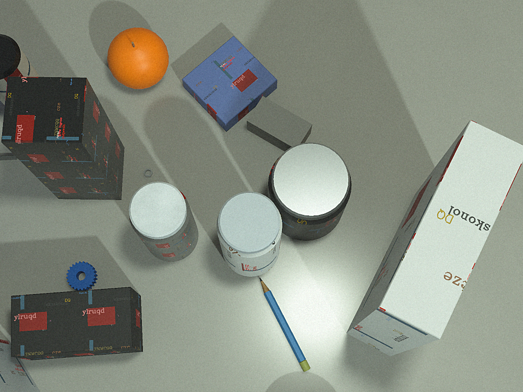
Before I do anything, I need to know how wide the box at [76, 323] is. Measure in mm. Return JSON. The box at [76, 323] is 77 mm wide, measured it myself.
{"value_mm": 77}
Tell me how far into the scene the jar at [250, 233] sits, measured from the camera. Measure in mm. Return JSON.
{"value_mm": 845}
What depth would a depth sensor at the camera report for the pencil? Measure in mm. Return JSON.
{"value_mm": 974}
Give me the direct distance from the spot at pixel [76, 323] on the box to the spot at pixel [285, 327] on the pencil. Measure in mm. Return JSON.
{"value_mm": 247}
